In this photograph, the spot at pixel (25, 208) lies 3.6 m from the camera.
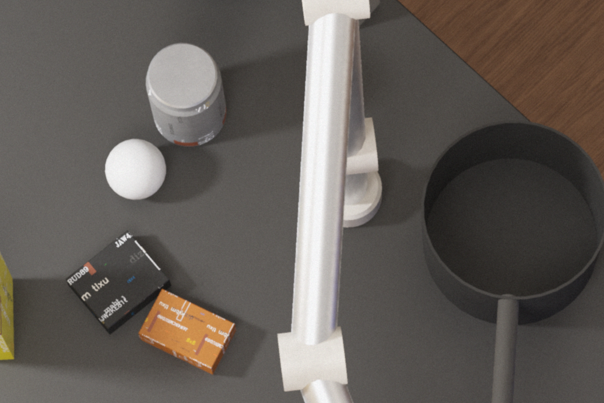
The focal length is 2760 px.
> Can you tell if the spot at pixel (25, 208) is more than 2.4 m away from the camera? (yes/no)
Yes
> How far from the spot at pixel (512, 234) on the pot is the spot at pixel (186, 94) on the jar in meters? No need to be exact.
0.5 m
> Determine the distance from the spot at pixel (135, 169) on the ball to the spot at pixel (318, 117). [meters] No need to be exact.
0.5 m
